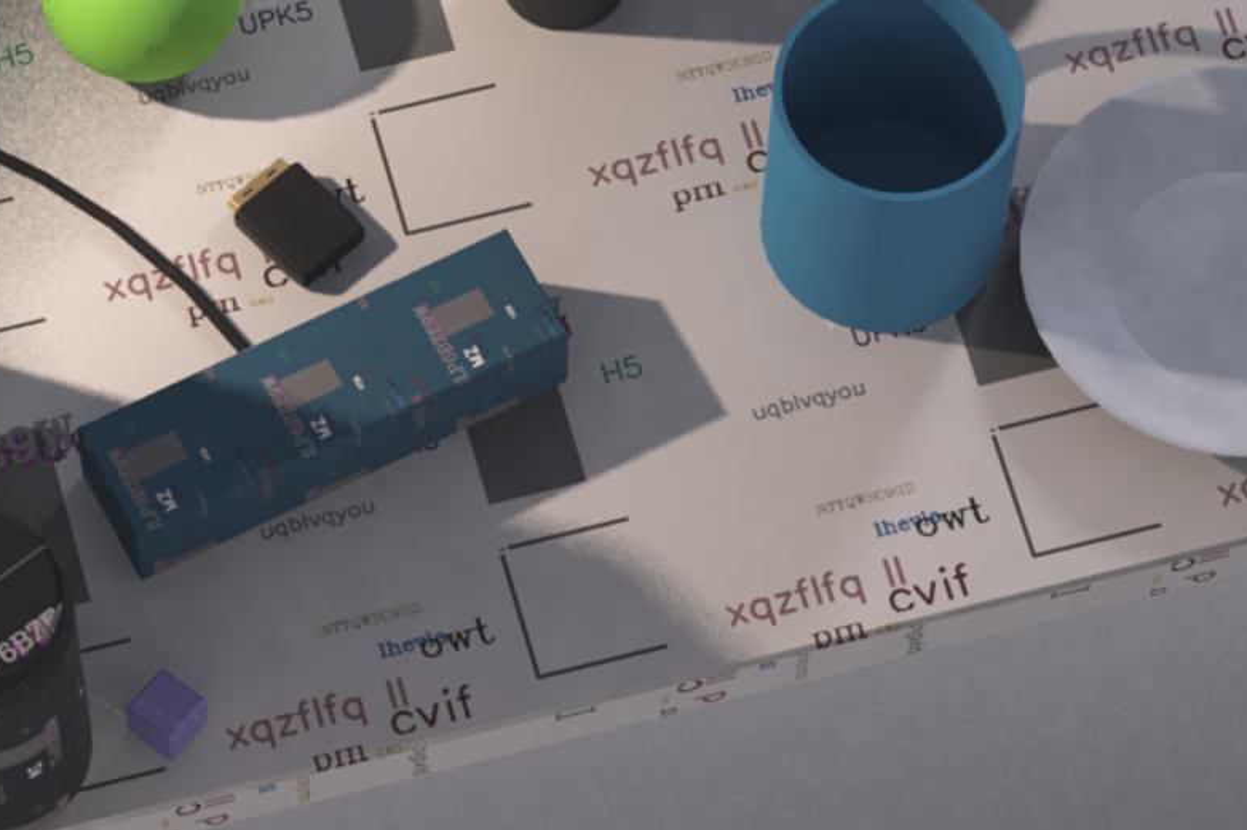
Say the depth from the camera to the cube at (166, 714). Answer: Approximately 2.19 meters.
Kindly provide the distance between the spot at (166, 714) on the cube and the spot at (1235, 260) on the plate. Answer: Around 0.43 meters.
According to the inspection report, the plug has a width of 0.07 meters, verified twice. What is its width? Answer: The answer is 0.07 meters.
